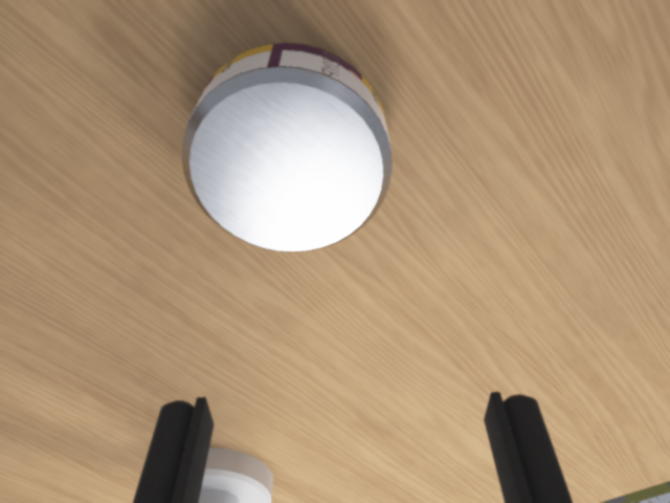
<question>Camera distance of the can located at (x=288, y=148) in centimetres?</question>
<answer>20</answer>
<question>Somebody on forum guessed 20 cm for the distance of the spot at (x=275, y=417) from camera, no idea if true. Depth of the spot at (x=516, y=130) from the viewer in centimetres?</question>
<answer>23</answer>
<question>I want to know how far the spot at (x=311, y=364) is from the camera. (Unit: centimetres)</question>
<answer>34</answer>
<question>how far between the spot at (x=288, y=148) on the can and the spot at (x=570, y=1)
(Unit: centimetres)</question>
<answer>12</answer>
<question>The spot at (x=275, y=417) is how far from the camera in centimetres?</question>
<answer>38</answer>
